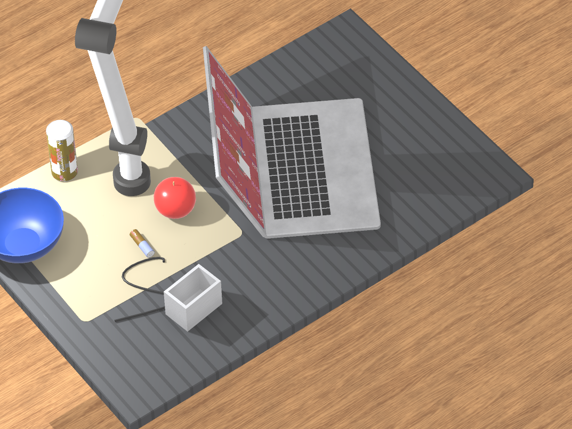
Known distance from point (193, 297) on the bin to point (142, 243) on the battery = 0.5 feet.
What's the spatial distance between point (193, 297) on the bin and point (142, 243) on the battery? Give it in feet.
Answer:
0.5 feet
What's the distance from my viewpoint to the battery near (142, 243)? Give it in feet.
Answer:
approximately 16.8 feet
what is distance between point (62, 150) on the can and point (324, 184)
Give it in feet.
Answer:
approximately 1.6 feet
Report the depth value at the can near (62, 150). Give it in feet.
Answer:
approximately 17 feet
